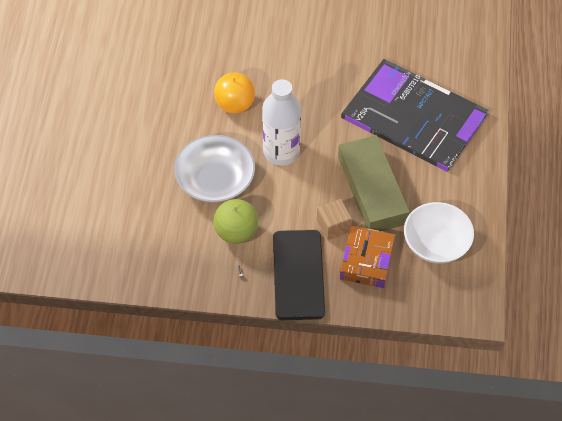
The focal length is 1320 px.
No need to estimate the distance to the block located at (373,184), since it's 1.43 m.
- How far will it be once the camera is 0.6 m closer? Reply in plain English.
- That would be 0.83 m.
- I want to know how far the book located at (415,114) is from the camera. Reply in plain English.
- 1.5 m from the camera.
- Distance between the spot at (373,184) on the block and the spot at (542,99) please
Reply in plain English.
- It comes to 0.73 m.
